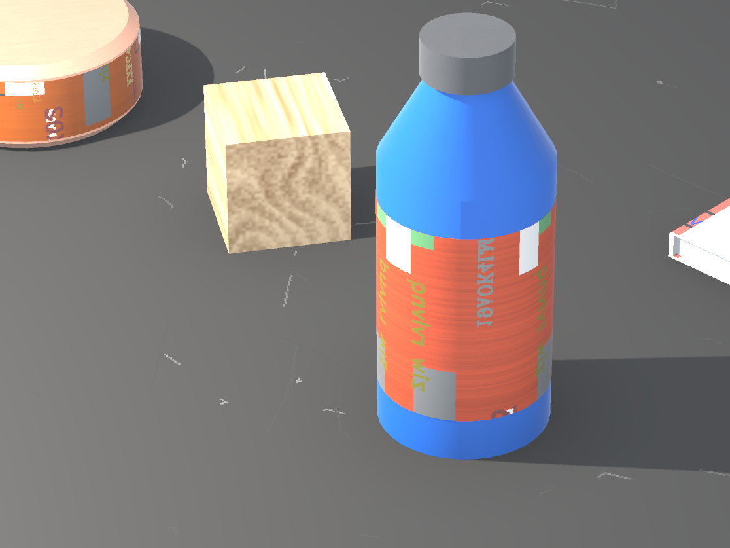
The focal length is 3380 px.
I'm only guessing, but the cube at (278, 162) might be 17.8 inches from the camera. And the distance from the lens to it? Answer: I'd say 46.9 inches.
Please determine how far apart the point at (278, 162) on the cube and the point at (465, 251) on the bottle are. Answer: About 6 inches.
